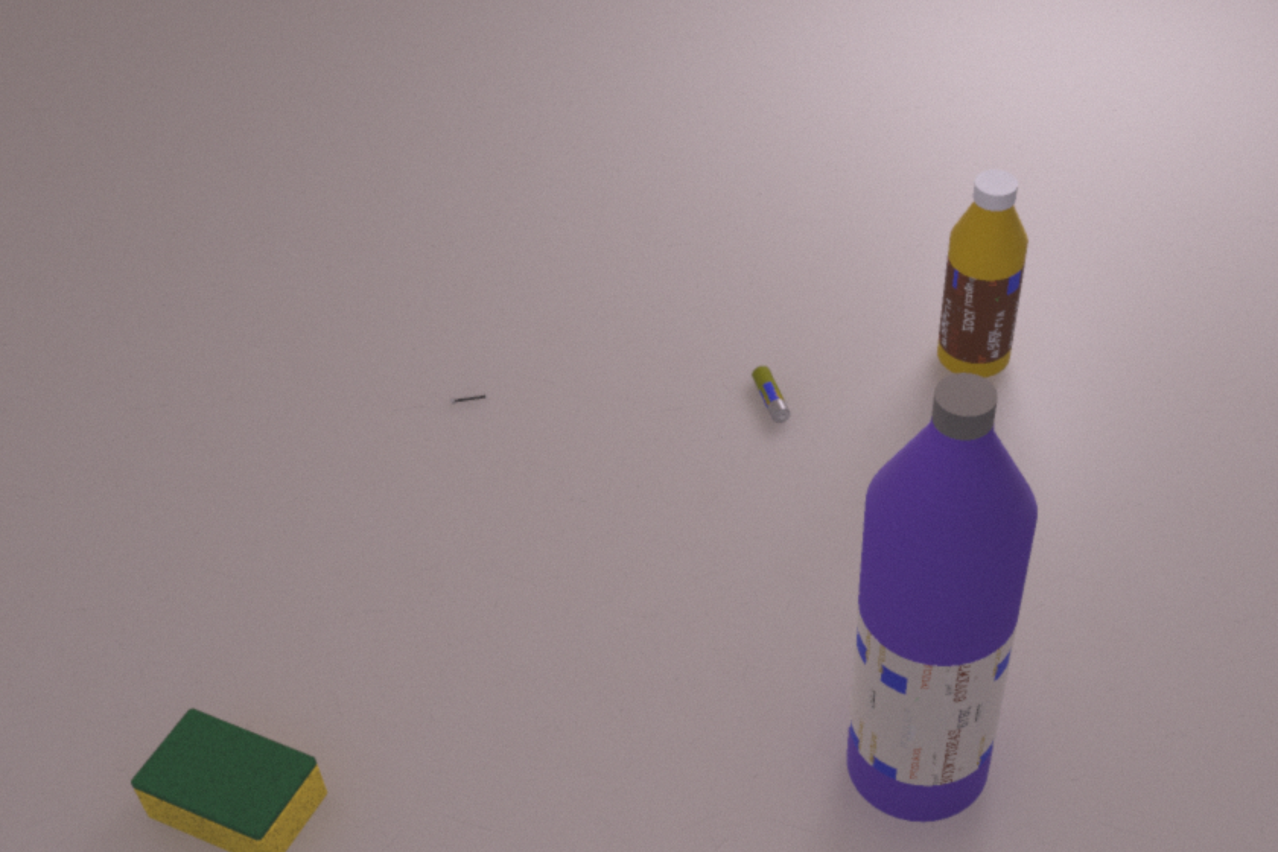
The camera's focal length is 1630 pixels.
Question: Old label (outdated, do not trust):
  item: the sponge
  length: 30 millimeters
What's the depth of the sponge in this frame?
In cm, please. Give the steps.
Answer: Physical size: about 10.1 cm
Edges: (152, 753), (307, 820)
Size in the image = sqrt((307 - 152)^2 + (820 - 753)^2) = 169 px
Depth = focal length * physical size / size in the image = 1630 * 10.1 / 169 = 97.4 cm
